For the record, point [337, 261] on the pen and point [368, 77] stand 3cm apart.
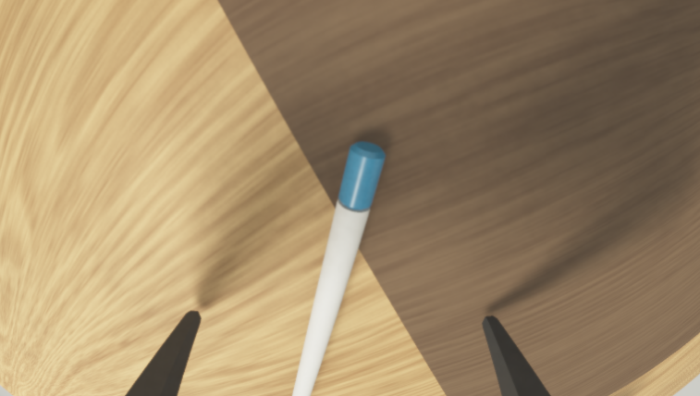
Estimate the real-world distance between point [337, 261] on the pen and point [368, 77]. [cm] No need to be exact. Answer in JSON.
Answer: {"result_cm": 3}
